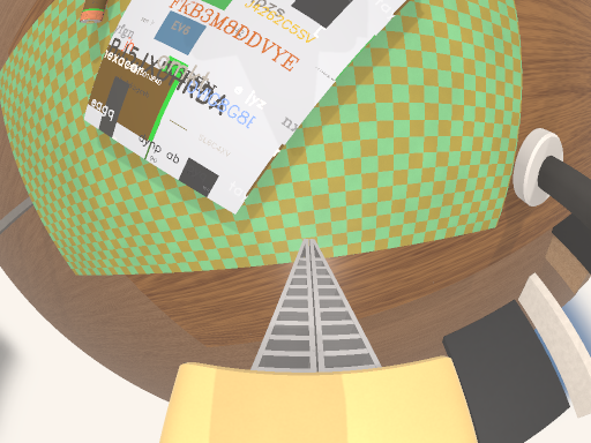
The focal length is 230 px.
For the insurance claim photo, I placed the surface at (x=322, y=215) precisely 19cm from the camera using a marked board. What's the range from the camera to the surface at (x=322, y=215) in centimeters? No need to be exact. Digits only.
19
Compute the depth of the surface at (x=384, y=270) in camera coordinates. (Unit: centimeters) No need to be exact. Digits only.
23
